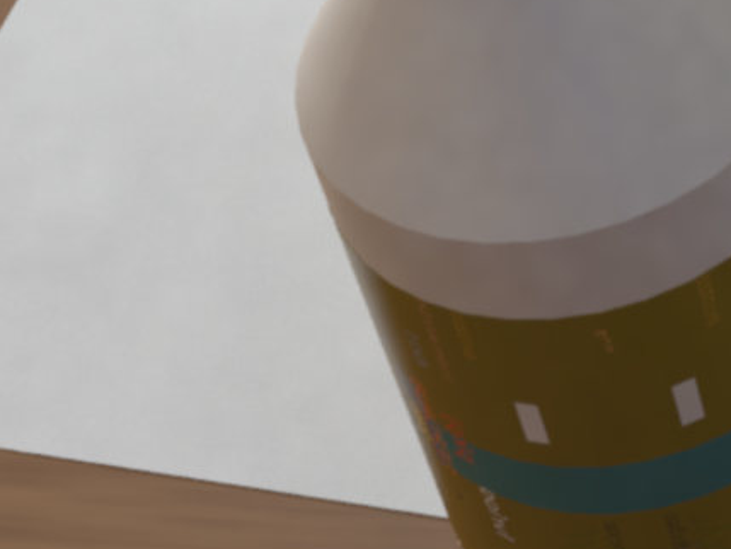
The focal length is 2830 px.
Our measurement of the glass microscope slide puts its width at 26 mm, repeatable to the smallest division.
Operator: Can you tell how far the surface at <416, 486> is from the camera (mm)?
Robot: 422 mm.
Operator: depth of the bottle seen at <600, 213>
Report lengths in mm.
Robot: 317 mm.
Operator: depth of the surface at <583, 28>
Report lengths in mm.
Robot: 313 mm.
